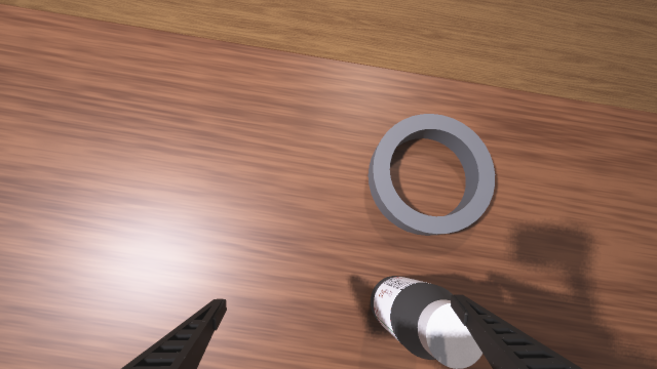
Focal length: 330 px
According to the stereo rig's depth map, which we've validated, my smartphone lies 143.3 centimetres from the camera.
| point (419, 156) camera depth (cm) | 30.5 |
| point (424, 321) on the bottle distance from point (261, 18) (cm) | 147.5 |
